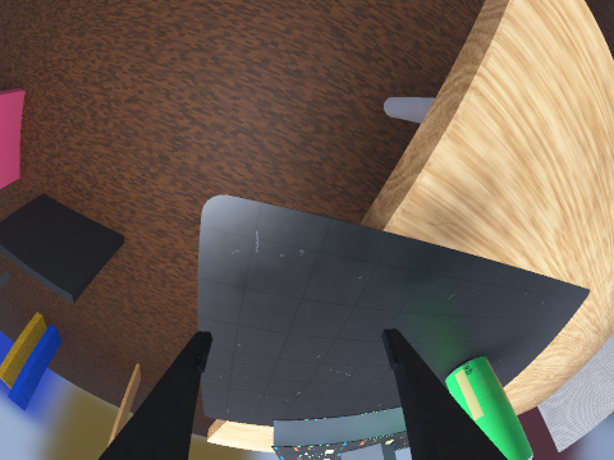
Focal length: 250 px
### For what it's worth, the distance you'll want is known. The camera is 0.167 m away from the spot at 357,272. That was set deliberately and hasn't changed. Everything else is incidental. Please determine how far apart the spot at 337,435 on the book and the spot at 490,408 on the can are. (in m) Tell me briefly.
0.211 m

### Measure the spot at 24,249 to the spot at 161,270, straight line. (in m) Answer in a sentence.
It comes to 1.016 m.

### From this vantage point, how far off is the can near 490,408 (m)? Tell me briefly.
Depth: 0.185 m.

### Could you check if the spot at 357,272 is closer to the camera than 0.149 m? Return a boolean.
false

